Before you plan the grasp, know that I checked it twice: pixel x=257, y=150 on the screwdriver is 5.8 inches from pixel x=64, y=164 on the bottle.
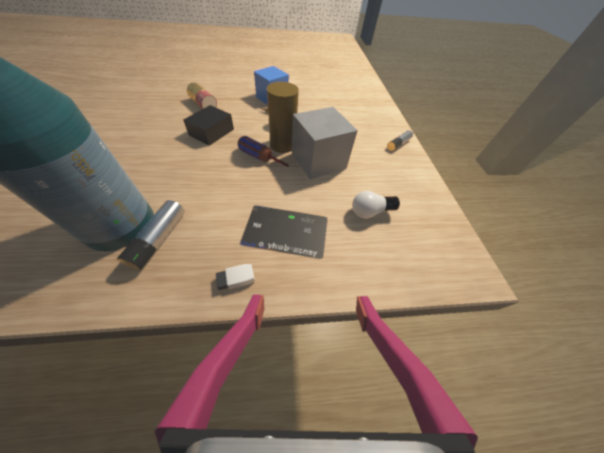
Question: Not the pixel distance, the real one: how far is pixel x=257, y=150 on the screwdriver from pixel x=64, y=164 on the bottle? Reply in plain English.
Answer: That's given as 5.8 inches.

